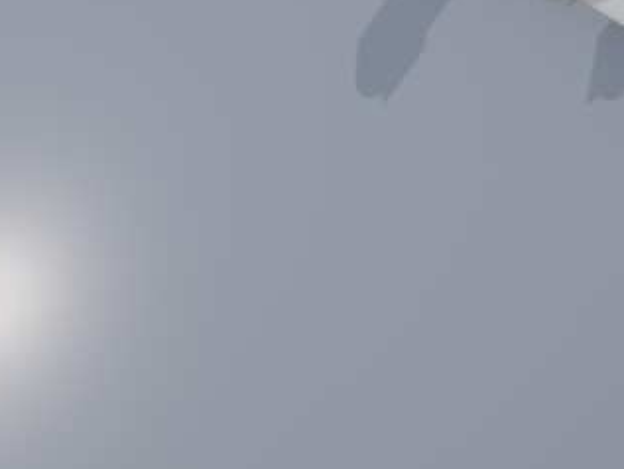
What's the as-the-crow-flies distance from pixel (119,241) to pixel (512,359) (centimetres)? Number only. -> 9.6
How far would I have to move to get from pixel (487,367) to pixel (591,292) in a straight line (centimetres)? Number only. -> 3
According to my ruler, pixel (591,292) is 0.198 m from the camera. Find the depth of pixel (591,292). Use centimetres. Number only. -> 19.8
